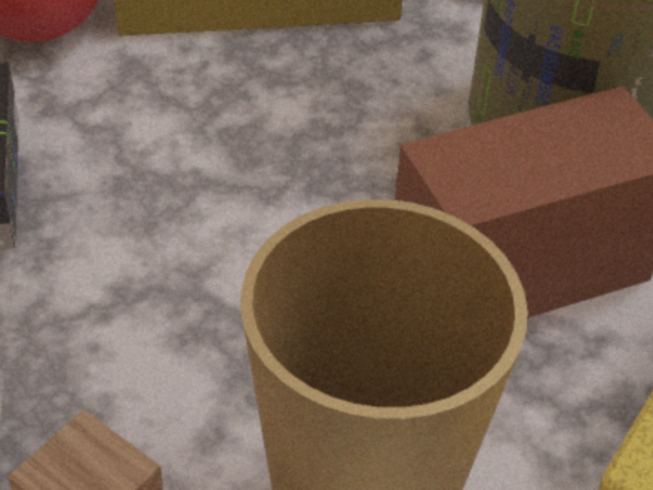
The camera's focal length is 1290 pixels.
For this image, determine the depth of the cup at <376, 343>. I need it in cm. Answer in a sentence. In camera coordinates, the cup at <376, 343> has a depth of 38 cm.
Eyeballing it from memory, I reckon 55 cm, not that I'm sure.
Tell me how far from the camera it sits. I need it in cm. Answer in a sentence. The camera is separated from the cup at <376, 343> by 38 cm.
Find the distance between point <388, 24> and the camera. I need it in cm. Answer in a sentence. In camera coordinates, point <388, 24> has a depth of 58 cm.
